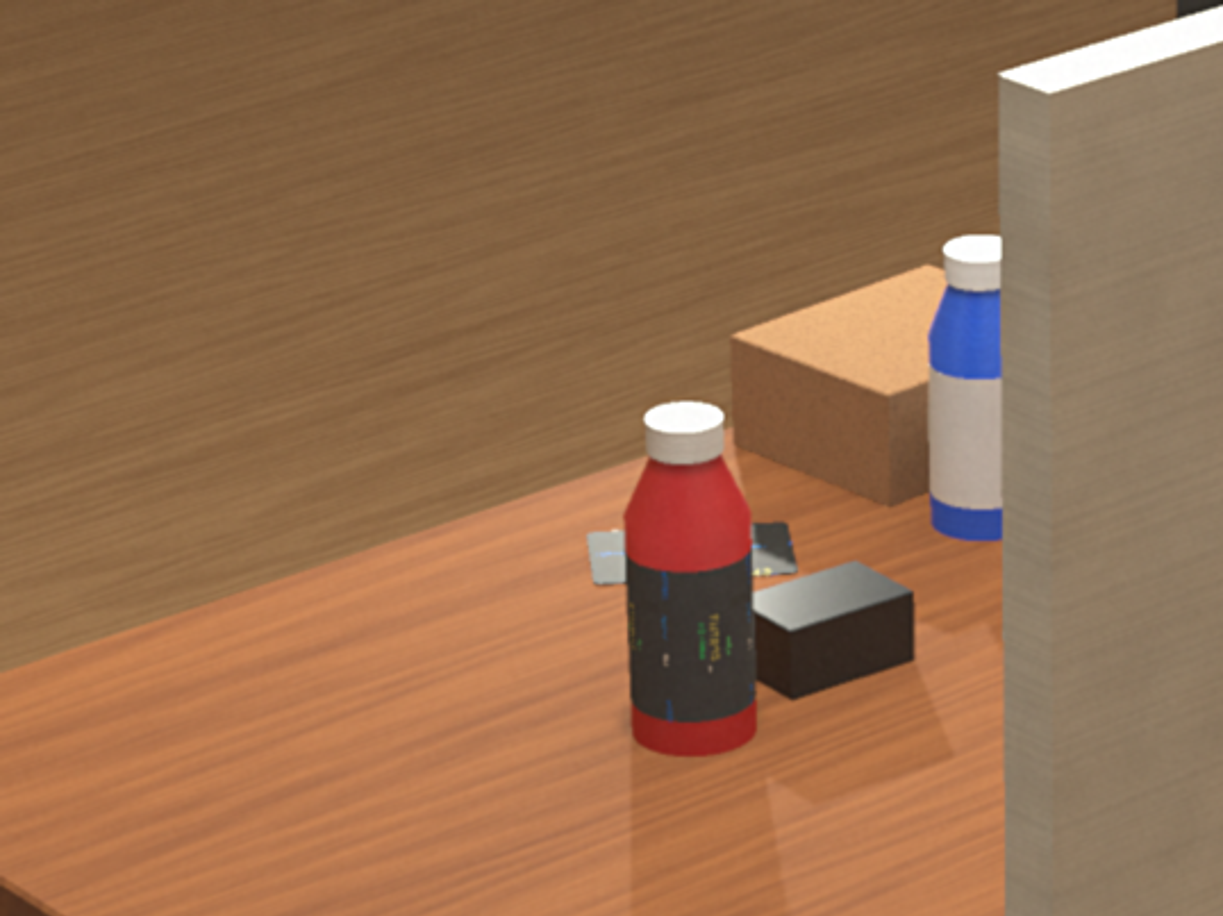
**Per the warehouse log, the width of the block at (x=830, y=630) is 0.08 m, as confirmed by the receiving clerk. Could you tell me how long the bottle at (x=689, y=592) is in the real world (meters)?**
About 0.17 m.

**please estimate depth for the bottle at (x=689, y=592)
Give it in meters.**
About 2.51 m.

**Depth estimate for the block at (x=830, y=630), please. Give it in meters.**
About 2.6 m.

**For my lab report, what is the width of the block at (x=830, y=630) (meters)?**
0.08 m.

